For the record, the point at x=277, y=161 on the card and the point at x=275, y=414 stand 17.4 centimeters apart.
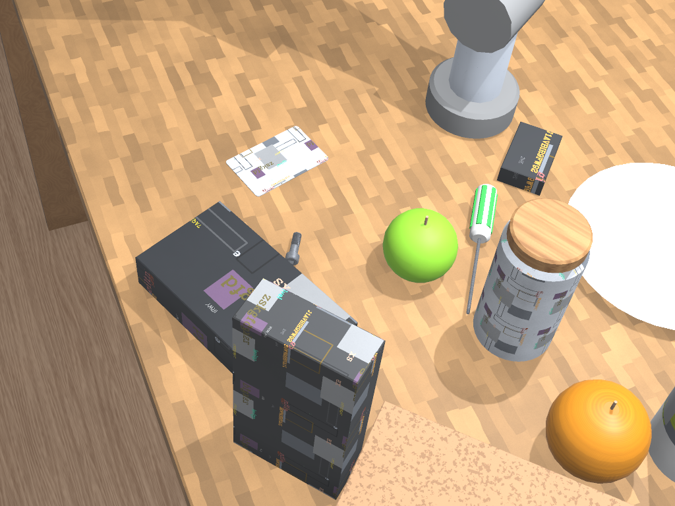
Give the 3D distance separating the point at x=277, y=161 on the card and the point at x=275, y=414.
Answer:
17.4 centimeters
